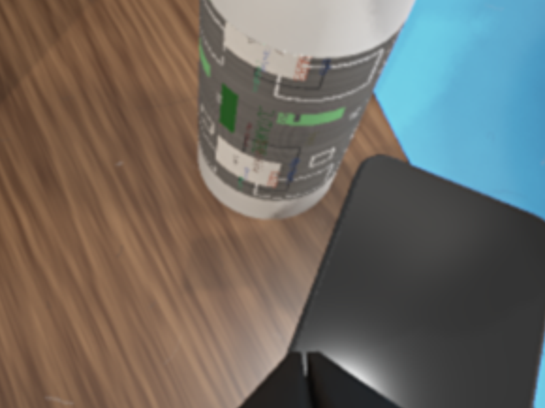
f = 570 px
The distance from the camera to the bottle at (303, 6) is 11.1 centimeters.
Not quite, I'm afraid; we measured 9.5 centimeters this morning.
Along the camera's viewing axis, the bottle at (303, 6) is 9.5 centimeters out.
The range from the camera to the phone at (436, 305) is 15.8 centimeters.
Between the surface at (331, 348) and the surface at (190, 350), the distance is 3.7 centimeters.
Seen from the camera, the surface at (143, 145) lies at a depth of 17.8 centimeters.
